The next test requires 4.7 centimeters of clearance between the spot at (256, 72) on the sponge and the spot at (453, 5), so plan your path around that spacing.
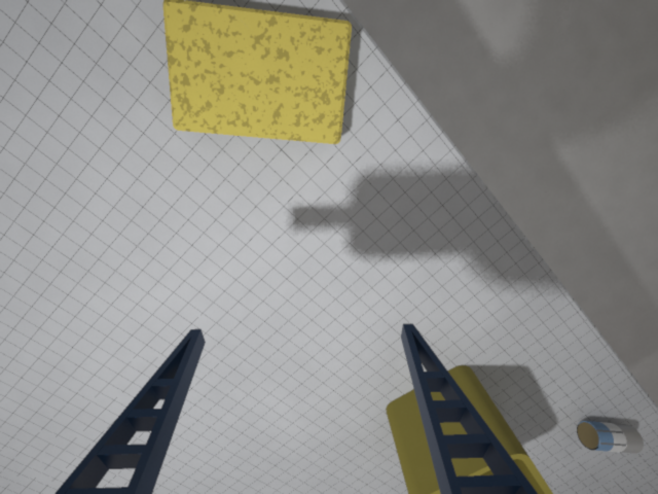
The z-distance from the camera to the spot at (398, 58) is 84.3 centimeters.
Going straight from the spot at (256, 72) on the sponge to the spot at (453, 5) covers 87.5 centimeters.
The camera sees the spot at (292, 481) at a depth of 34.6 centimeters.
